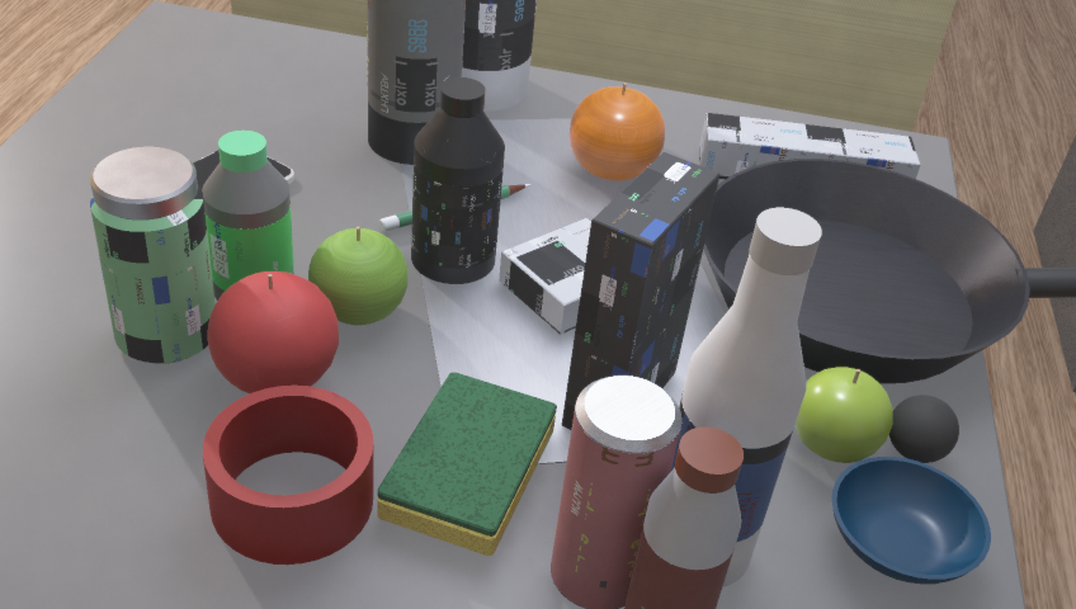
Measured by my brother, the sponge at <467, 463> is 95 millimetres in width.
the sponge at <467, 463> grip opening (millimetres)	95
